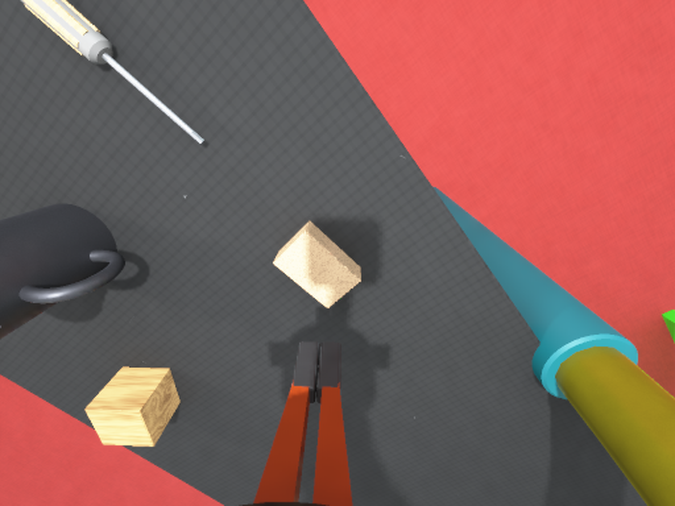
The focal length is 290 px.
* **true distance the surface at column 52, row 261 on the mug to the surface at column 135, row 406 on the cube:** 17cm
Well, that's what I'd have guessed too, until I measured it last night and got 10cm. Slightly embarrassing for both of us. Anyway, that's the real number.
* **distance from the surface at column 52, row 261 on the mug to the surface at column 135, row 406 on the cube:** 10cm
